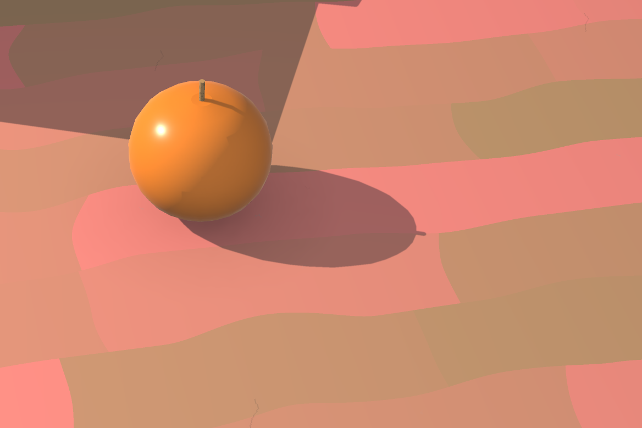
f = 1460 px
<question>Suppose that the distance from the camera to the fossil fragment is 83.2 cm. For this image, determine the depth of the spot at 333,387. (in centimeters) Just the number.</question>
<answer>59.4</answer>
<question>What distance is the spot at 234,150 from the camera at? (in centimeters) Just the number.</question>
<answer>62.3</answer>
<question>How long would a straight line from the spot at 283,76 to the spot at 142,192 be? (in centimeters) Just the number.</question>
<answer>13</answer>
